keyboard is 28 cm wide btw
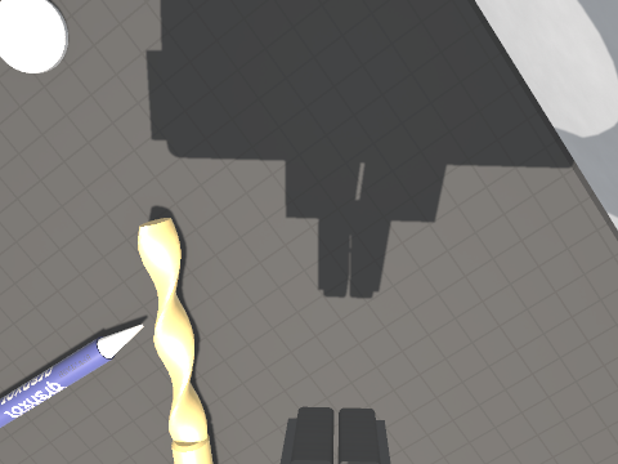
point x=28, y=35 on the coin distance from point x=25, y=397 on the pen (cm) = 10.2
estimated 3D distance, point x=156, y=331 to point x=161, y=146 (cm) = 5.1
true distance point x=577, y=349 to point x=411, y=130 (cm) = 7.9
